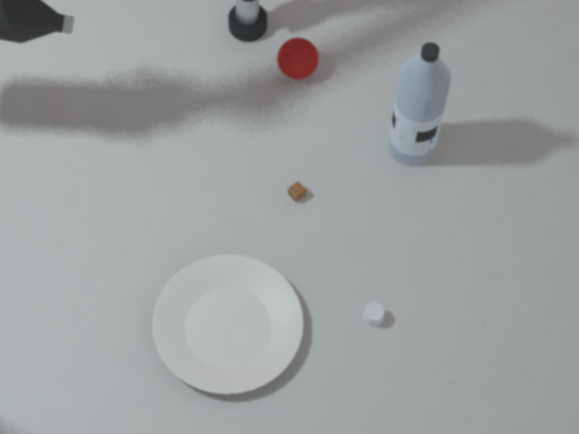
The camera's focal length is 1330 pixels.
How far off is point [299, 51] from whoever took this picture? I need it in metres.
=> 2.47 meters
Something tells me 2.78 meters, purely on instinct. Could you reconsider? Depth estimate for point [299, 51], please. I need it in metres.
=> 2.47 meters
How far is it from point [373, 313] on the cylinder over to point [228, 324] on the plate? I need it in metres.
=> 0.25 meters
